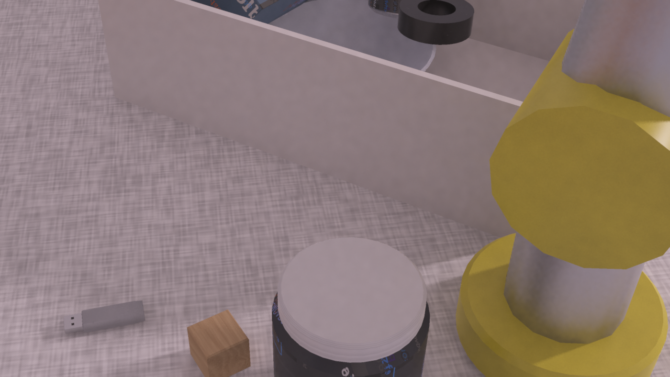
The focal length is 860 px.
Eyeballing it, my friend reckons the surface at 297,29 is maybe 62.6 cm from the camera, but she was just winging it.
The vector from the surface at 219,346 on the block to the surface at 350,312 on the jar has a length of 12.1 cm.
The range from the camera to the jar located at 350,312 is 44.8 cm.
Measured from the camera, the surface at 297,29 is 82.3 cm away.
